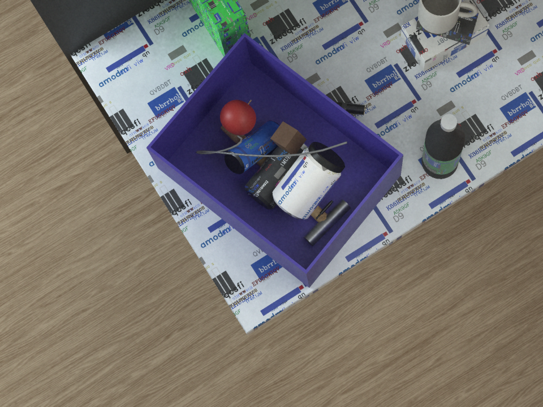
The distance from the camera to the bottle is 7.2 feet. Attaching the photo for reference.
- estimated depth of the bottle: 7.2 feet
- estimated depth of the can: 7.5 feet
